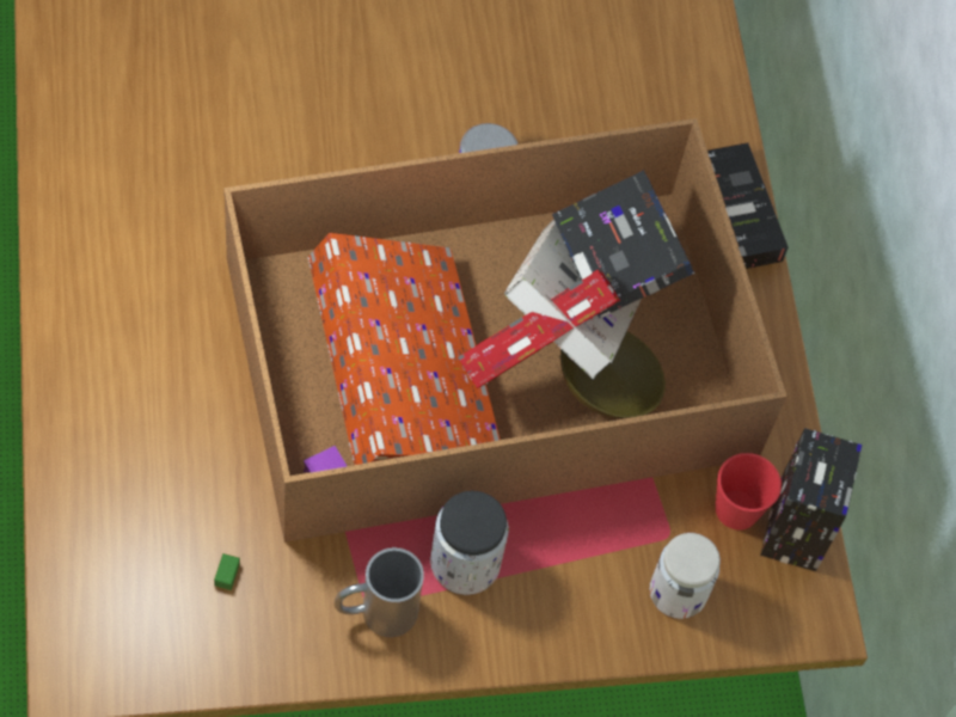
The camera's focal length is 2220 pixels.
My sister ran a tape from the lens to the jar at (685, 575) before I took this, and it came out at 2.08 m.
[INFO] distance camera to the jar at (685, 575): 2.08 m.
